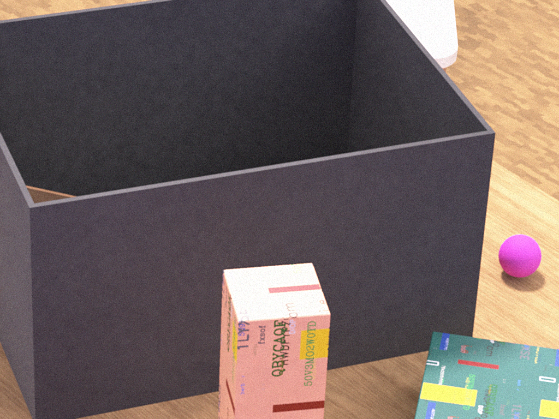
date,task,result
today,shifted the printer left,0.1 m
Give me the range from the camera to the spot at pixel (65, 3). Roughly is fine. 4.3 m
